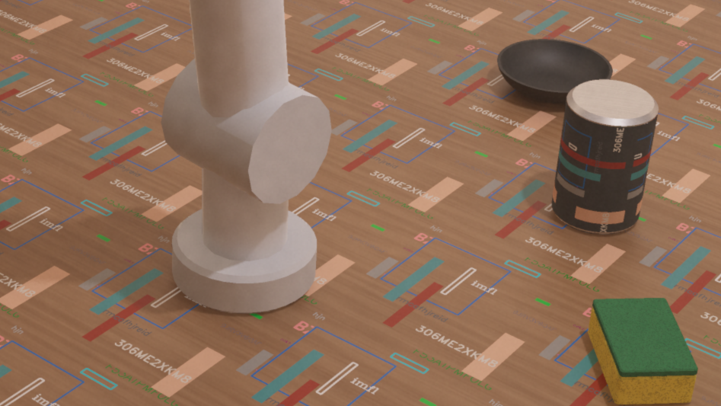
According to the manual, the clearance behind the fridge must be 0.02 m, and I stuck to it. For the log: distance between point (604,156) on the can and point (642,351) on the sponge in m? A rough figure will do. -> 0.2 m
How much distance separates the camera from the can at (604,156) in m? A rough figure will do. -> 1.24 m
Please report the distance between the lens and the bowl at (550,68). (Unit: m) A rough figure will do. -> 1.52 m
